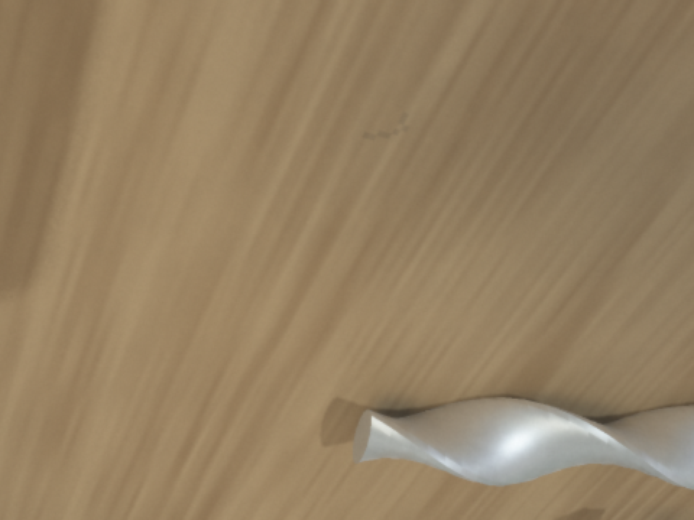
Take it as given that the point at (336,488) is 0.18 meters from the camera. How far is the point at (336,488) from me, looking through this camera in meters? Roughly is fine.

0.18

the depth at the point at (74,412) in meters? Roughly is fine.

0.16

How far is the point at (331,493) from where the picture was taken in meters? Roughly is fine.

0.18

